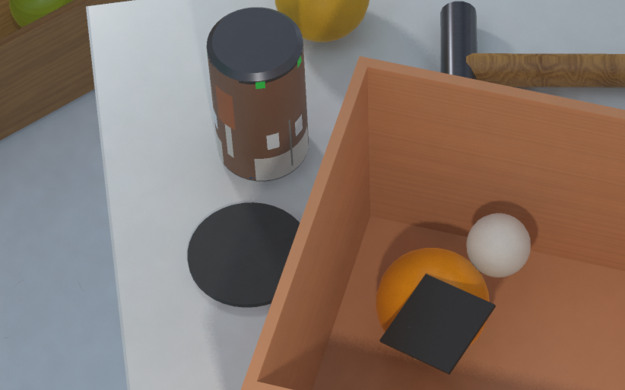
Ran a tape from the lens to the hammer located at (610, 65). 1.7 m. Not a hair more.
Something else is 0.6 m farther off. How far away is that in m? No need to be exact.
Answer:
That comes to 2.3 m.
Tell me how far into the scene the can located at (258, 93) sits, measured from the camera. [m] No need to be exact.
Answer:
Depth: 1.6 m.
